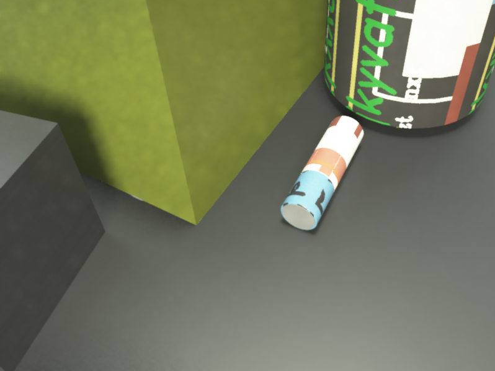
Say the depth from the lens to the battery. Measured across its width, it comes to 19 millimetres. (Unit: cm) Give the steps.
Physical size ≈ 1.9 cm (from the question)
Edges: (306, 163), (339, 181)
Size in the image = √((339 − 306)² + (181 − 163)²) = 38 px
Focal length ≈ 530 px
Distance from the camera = focal length × physical size ÷ size in the image = 530 × 1.9 ÷ 38 = 26.5 cm
